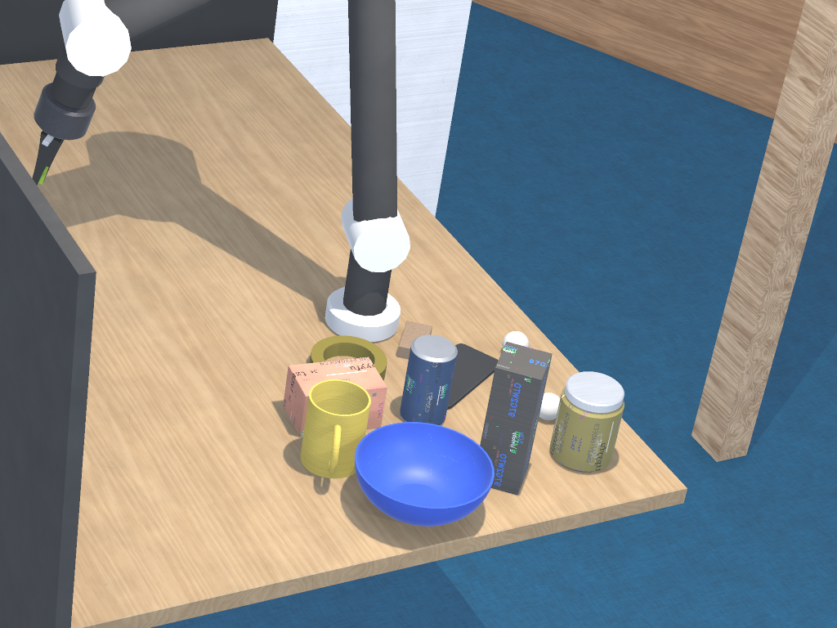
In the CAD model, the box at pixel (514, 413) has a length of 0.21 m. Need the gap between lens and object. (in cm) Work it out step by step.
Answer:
Real span ~ 21.0 cm (given)
Edge pixels: (496, 489), (526, 346)
Span in the image = sqrt((526 - 496)**2 + (489 - 346)**2) = 146 px
Focal length ~ 2150 px
Depth = focal length * real span / span in the image = 2150 * 21.0 / 146 = 309.2 cm
